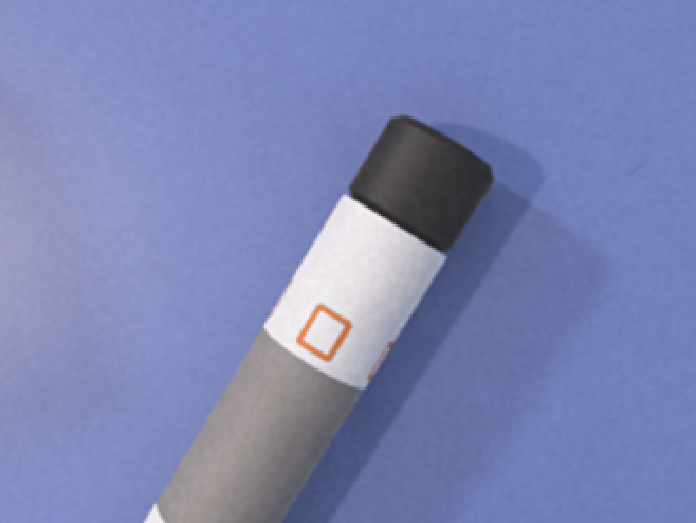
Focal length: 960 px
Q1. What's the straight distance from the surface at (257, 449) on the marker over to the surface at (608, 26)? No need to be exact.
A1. approximately 7 centimeters

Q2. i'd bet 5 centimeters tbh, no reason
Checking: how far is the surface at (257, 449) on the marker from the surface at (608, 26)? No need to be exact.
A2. approximately 7 centimeters

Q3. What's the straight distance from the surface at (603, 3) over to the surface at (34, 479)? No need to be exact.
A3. approximately 10 centimeters

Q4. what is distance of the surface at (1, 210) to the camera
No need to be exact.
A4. approximately 13 centimeters

